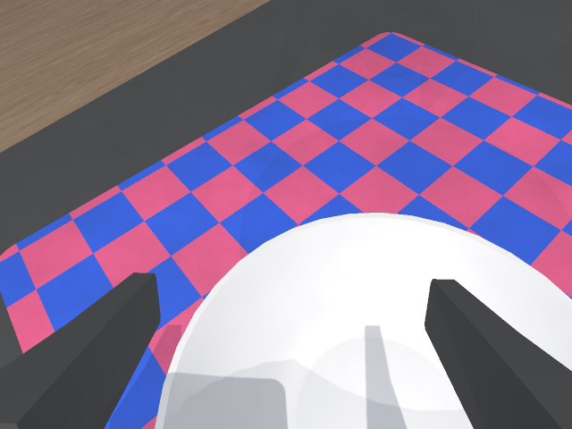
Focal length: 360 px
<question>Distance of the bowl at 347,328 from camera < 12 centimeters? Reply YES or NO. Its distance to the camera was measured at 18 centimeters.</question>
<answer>NO.</answer>
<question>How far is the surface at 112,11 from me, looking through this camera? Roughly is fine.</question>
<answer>202 centimeters.</answer>
